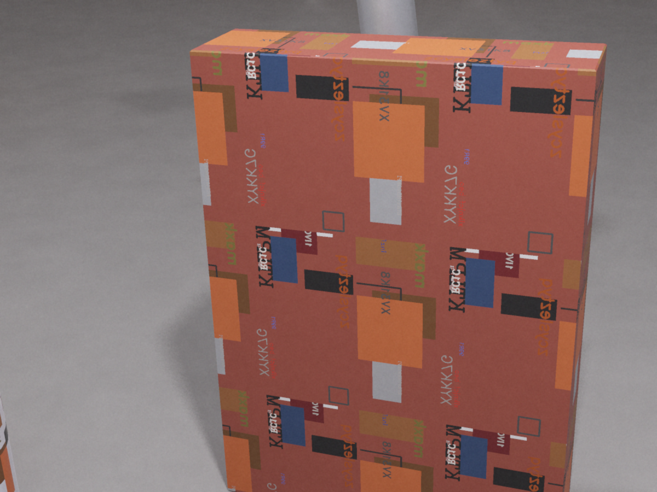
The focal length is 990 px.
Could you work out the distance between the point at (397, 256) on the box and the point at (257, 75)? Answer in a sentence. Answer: Measured in 3D, the distance from the point at (397, 256) on the box to the point at (257, 75) is 11.7 cm.
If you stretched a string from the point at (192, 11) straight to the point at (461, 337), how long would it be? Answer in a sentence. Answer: As the crow flies, the point at (192, 11) to the point at (461, 337) is 174.9 cm.
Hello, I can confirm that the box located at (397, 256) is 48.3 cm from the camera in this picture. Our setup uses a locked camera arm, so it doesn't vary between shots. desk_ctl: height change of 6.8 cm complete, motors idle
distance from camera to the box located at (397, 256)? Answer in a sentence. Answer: Along the camera's viewing axis, the box located at (397, 256) is 48.3 cm out.
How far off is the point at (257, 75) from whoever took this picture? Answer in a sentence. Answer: The camera is separated from the point at (257, 75) by 47 cm.
